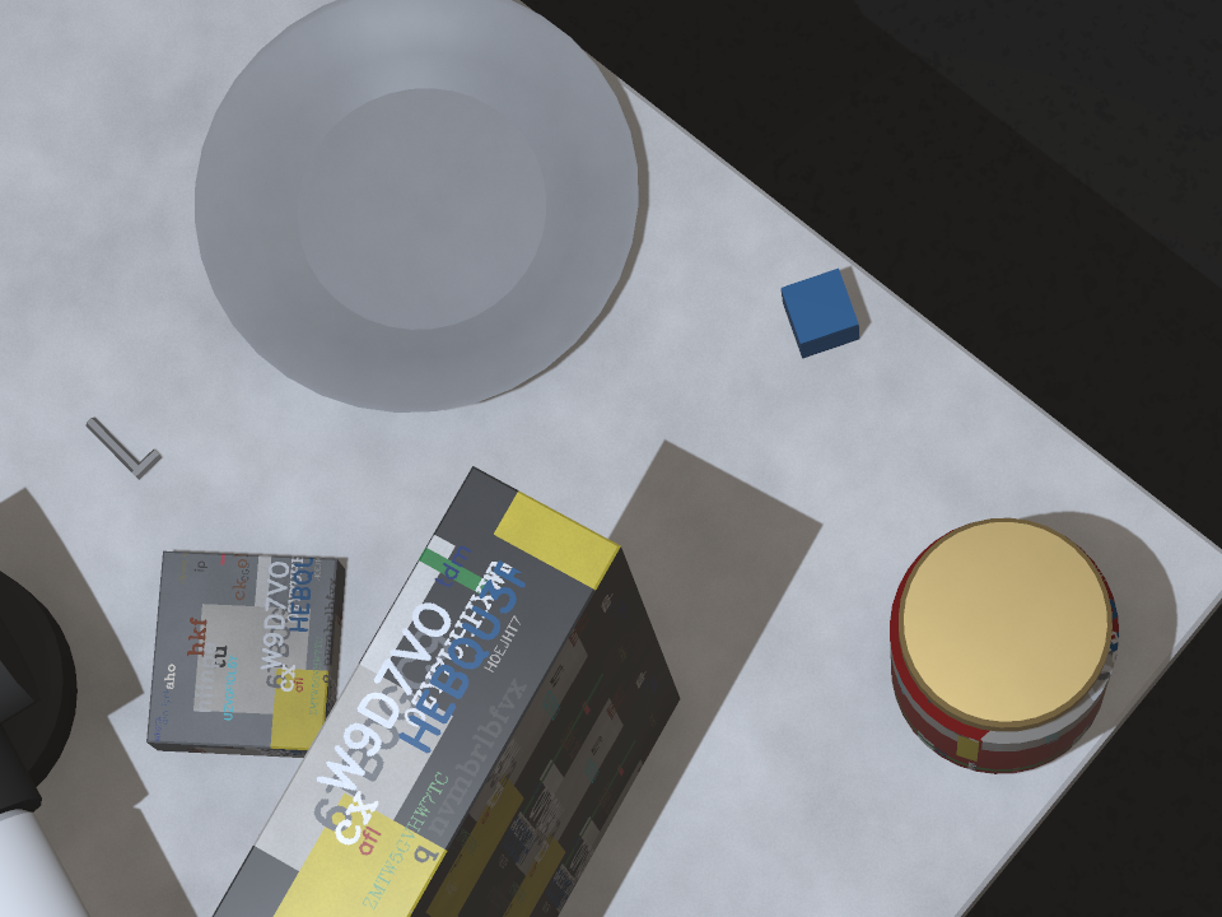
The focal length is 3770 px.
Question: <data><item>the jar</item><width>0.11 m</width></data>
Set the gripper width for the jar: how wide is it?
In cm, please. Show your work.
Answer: Physical span = 11.0 cm, as given
No estimate is needed, so the answer is 11.0 cm.
